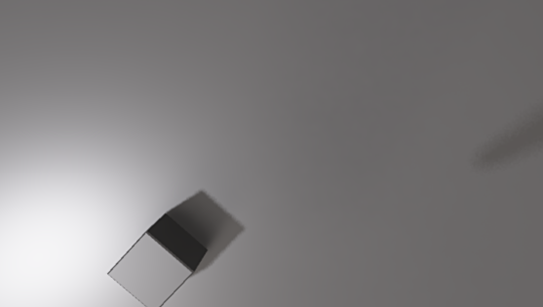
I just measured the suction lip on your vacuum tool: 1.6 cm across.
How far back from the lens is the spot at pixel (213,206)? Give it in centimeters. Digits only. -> 27.3
